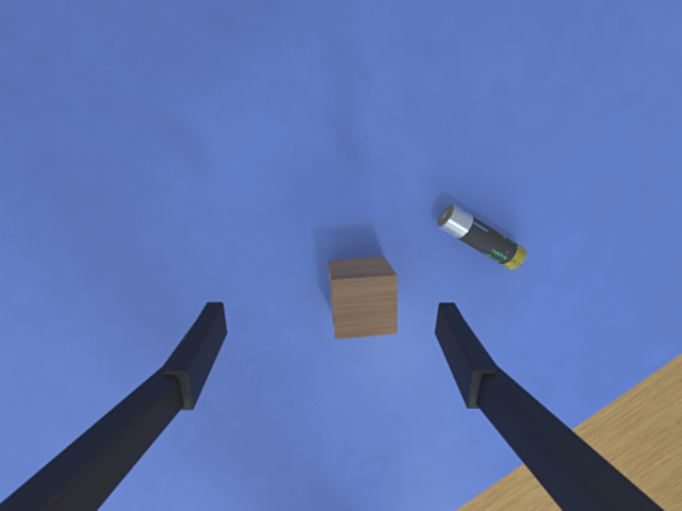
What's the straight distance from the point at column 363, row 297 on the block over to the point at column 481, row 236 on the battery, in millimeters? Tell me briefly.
Just about 71 mm.
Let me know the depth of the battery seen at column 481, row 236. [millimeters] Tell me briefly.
190 mm.
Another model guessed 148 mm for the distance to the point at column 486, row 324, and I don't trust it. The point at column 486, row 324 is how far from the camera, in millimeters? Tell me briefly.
Depth: 221 mm.
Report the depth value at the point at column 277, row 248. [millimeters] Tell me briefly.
197 mm from the camera.
